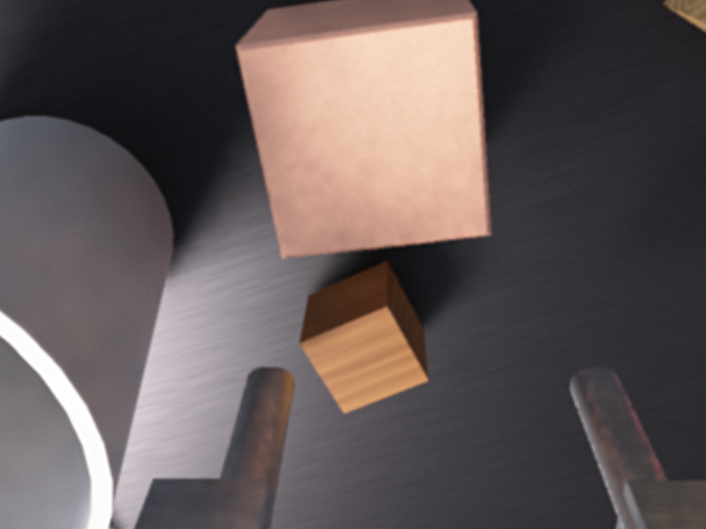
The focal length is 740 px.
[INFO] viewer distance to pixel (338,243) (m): 0.153
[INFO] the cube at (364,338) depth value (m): 0.186
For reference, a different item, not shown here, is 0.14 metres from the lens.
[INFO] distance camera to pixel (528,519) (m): 0.245
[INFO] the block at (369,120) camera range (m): 0.141
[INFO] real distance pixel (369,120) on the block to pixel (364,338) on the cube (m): 0.064
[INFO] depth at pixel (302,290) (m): 0.208
